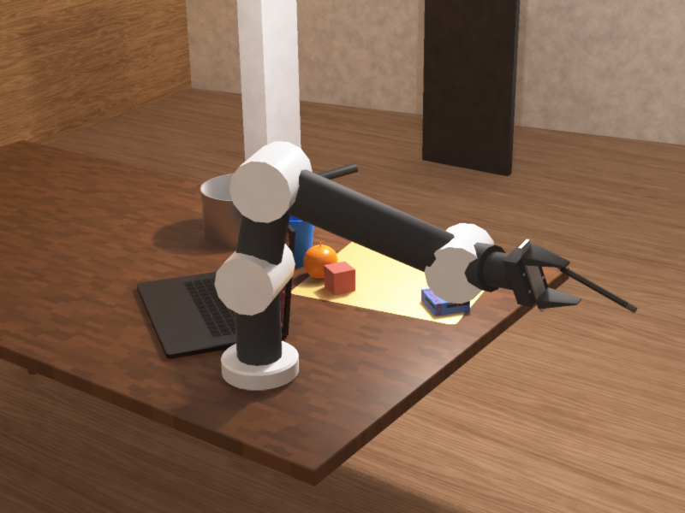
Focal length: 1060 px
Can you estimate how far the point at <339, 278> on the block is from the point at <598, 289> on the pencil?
The distance is about 0.67 meters.
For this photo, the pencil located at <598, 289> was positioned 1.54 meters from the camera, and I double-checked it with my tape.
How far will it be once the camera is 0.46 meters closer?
Going by the figure you gave, it's 1.08 meters.
